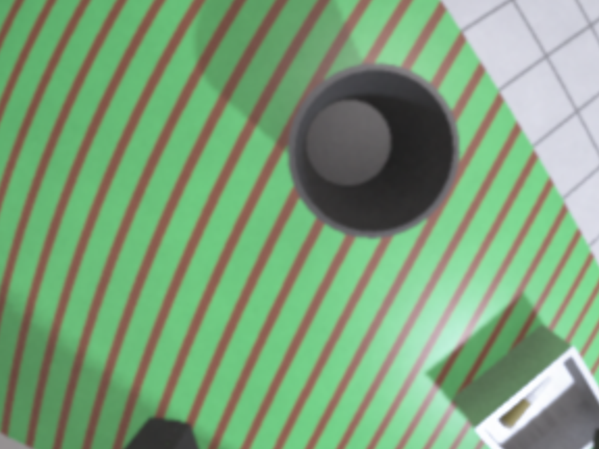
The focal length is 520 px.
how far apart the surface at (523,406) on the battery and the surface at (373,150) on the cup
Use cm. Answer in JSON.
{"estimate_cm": 21}

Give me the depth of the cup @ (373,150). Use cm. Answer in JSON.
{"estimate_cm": 29.5}

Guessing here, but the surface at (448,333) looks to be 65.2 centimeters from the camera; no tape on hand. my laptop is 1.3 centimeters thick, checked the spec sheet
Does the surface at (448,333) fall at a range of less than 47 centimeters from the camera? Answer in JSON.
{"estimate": true}

